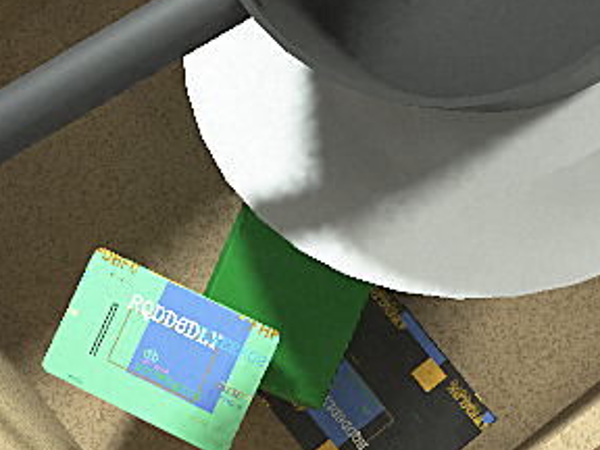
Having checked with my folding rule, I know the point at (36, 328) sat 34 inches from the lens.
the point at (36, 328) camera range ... 34 inches.
